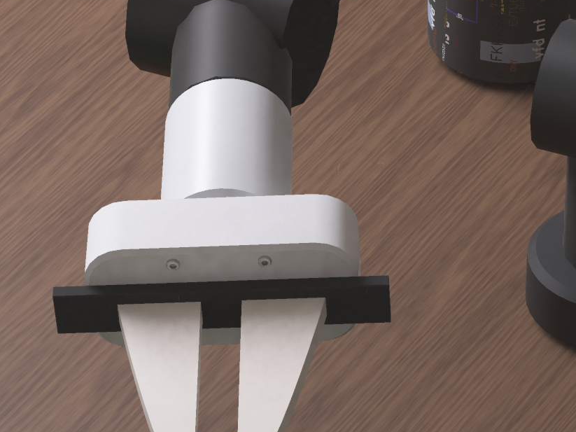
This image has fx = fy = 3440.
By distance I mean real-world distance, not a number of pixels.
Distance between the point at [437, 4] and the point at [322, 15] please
Roughly 0.42m in a straight line.
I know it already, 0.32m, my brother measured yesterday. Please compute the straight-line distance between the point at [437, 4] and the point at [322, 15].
Using the given value, 0.32m.
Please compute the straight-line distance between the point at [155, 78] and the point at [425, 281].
0.17m
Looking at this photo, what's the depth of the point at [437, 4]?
1.38m from the camera.
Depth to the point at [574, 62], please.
1.2m.
